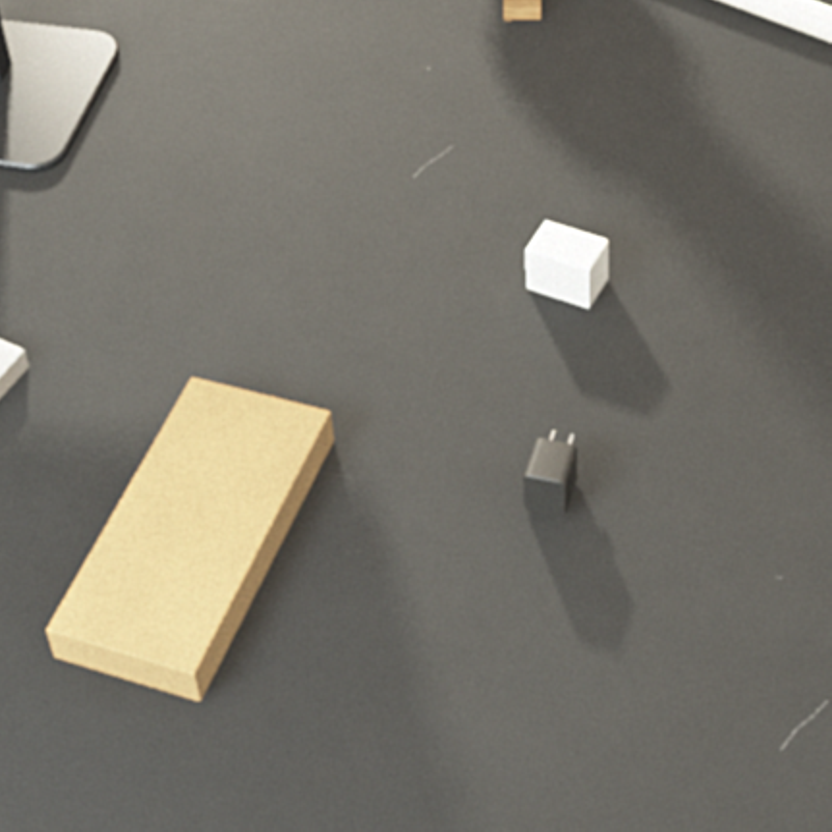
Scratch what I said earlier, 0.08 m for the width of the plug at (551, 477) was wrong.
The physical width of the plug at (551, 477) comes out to 0.03 m.
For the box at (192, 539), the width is 0.11 m.
